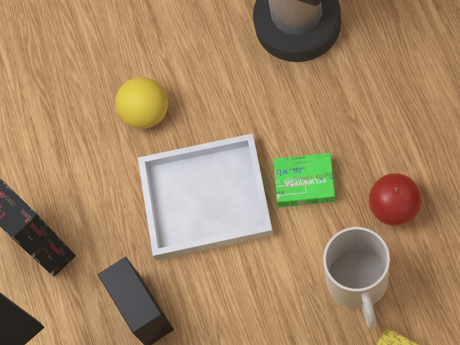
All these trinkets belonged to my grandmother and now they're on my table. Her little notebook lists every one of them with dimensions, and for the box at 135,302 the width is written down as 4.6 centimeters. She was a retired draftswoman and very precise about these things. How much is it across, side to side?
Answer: 4.6 centimeters
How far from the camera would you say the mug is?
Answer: 142.9 centimeters
